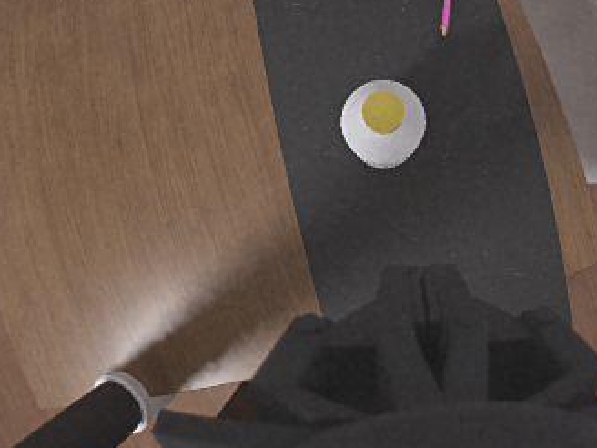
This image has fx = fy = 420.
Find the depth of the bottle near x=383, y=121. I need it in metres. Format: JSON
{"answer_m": 0.278}

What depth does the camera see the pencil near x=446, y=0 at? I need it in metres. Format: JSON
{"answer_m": 0.389}

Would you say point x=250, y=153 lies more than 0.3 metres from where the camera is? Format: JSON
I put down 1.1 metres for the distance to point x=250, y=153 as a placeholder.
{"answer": true}

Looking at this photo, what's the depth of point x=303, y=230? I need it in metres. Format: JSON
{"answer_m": 0.451}

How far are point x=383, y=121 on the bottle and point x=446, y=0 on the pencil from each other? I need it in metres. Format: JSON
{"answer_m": 0.227}

